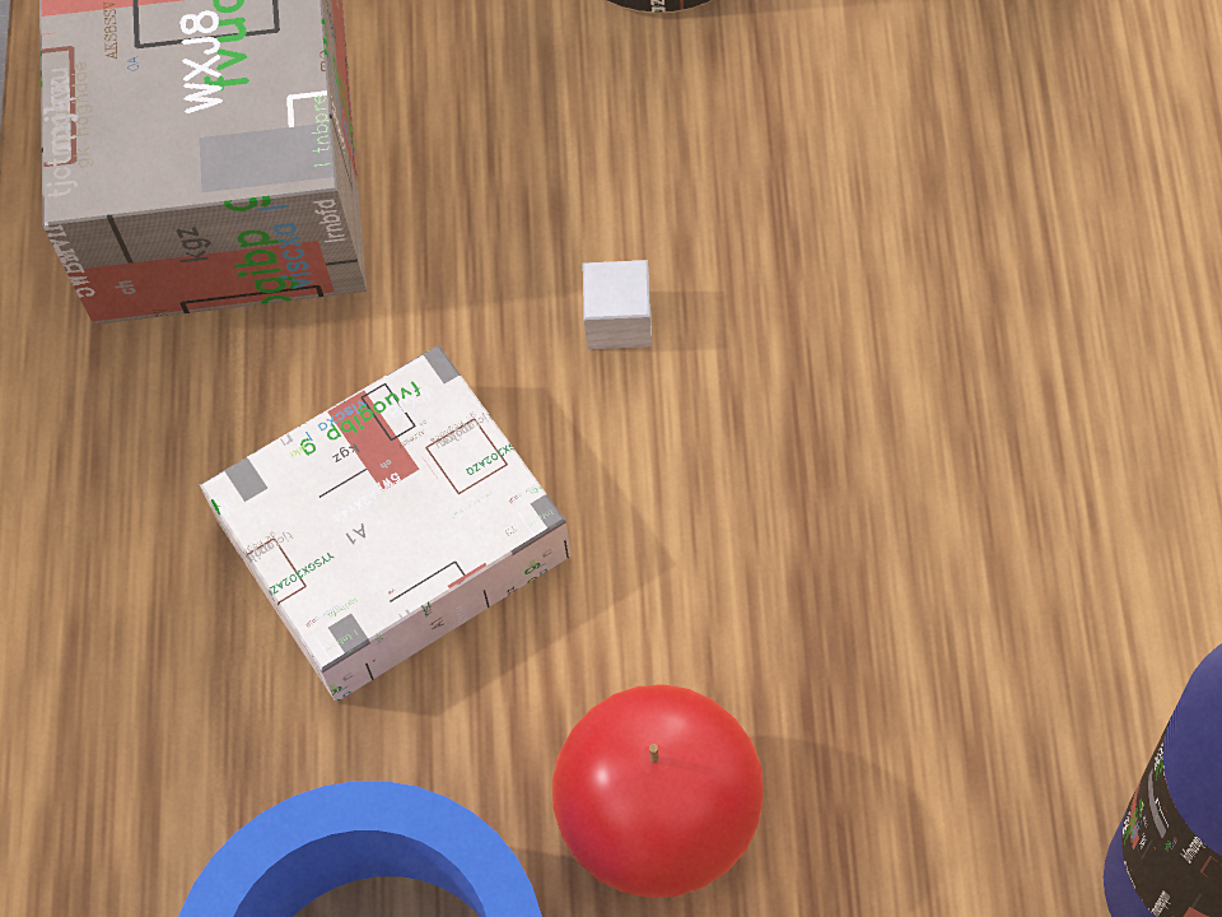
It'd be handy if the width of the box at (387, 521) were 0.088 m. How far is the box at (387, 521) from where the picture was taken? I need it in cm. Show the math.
Physical span ≈ 8.9 cm
Opposite edges: (266, 594), (509, 443)
Span in the image = √((509 − 266)² + (594 − 443)²) = 286 px
Focal length ≈ 2360 px
Distance = focal length × physical span / span in the image = 2360 × 8.9 / 286 = 73.4 cm
